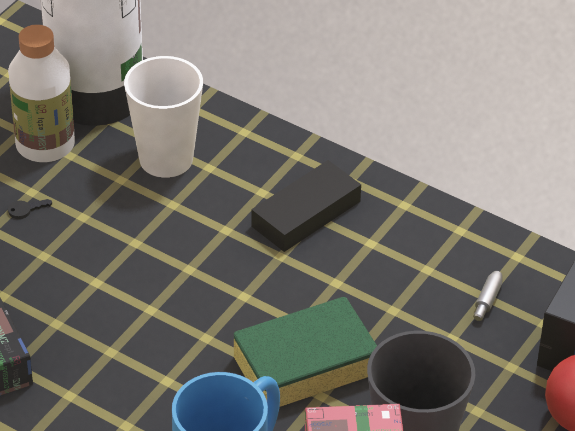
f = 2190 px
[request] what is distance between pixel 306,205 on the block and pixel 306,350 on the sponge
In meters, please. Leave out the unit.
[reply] 0.17
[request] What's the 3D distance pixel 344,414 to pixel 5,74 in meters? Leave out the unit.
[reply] 0.66
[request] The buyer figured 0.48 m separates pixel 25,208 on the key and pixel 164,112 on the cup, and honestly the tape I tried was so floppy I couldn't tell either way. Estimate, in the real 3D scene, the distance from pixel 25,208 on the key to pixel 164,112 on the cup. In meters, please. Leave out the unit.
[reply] 0.15
